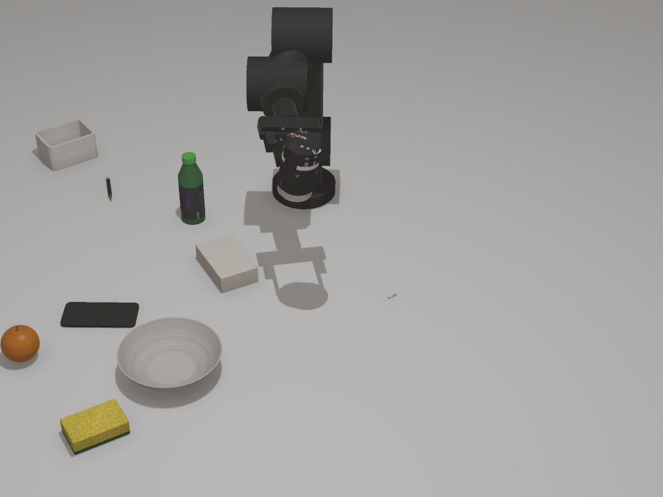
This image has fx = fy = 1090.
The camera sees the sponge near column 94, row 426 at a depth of 1.9 metres.
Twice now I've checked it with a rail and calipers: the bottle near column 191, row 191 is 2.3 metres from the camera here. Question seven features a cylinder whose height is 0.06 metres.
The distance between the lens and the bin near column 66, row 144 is 2.5 metres.
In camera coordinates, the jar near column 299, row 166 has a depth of 1.9 metres.
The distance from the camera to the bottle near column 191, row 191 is 2.3 metres.
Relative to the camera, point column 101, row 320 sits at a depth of 2.1 metres.
